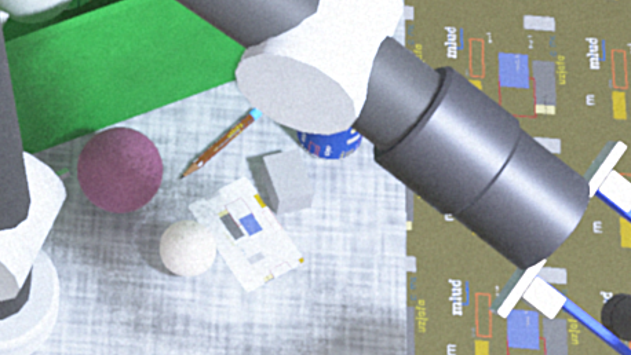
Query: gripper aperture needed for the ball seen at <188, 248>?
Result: 0.04 m.
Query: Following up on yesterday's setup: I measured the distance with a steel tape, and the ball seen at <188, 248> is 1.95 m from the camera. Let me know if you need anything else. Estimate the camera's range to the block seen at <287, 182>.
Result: 2 m.
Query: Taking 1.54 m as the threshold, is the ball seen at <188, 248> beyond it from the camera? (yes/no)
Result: Yes.
